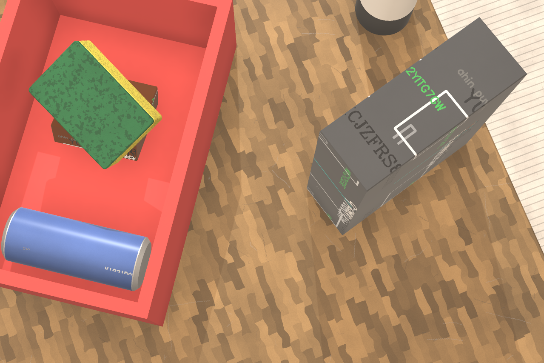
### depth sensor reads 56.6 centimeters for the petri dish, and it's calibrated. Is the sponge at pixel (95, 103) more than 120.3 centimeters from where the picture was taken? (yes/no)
no

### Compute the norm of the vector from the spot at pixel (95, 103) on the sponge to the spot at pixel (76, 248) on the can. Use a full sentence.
The Euclidean distance from the spot at pixel (95, 103) on the sponge to the spot at pixel (76, 248) on the can measures 13.7 centimeters.

